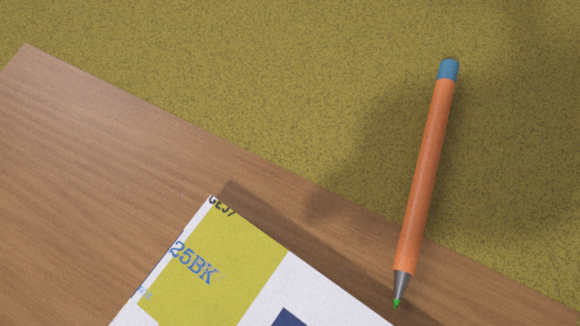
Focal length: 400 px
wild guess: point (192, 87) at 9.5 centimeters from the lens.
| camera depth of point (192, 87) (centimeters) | 26.3 |
